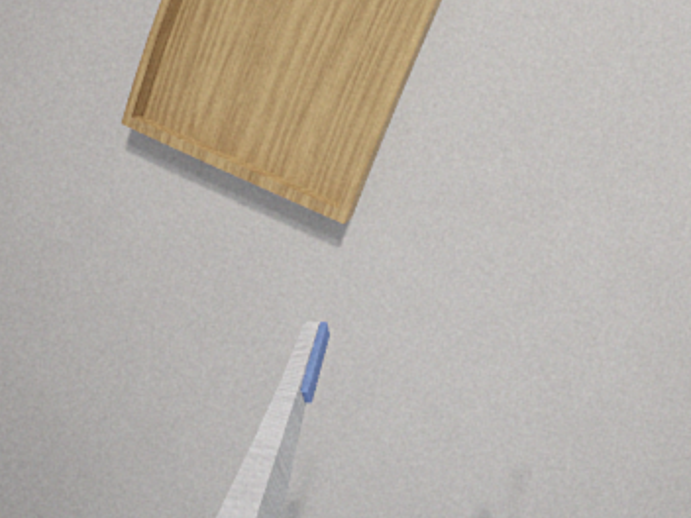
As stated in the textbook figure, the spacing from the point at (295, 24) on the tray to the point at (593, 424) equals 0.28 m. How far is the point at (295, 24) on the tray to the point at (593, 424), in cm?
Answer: 28 centimetres
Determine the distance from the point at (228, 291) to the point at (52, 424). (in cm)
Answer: Around 21.2 centimetres
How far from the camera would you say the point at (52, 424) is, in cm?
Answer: Around 41.8 centimetres
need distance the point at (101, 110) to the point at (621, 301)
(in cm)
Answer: Around 32.5 centimetres
